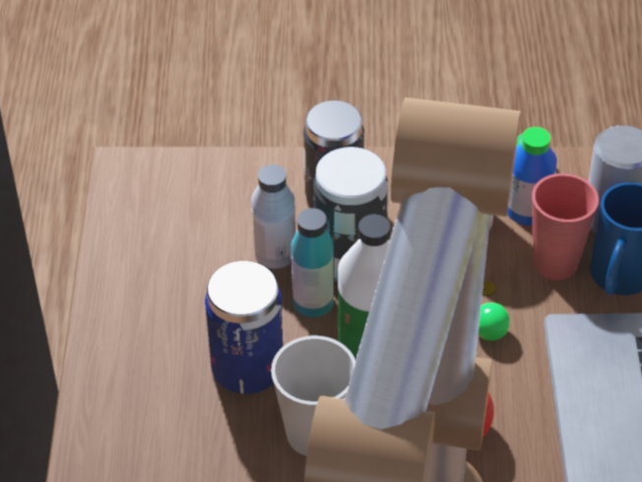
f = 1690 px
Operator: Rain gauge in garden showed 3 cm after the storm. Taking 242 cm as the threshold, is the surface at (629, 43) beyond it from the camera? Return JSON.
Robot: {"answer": true}
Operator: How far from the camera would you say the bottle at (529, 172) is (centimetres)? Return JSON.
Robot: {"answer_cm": 186}
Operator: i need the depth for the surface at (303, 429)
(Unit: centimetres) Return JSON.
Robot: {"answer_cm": 167}
